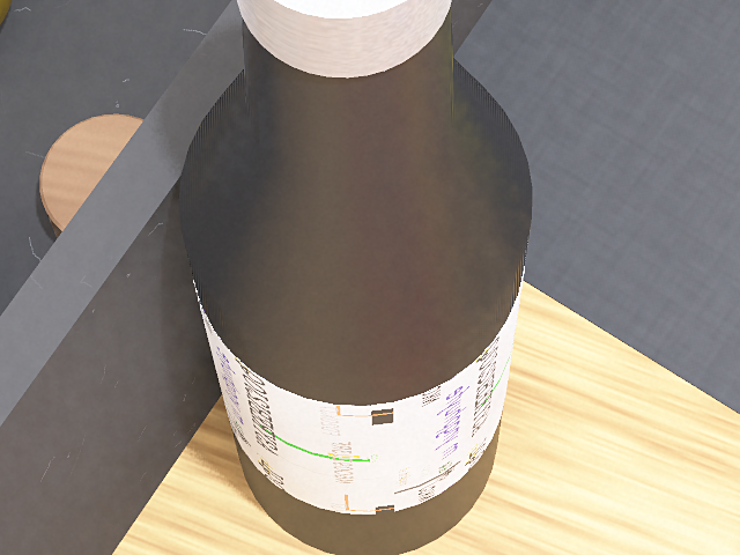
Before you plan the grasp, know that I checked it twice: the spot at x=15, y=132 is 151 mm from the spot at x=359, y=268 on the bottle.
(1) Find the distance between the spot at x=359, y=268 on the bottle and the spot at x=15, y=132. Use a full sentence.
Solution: The 3D distance between the spot at x=359, y=268 on the bottle and the spot at x=15, y=132 comes to 151 mm.
